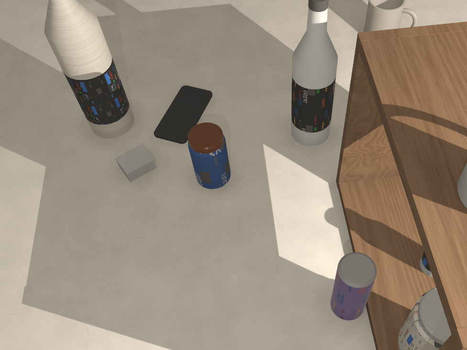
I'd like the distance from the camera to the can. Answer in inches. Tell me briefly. The depth of the can is 25.8 inches.
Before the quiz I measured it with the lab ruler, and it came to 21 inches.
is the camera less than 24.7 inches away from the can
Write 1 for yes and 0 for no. 1
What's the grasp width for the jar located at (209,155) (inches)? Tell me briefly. For the jar located at (209,155), the width is 2 inches.
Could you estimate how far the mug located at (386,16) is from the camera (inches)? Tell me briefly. In camera coordinates, the mug located at (386,16) has a depth of 33.7 inches.
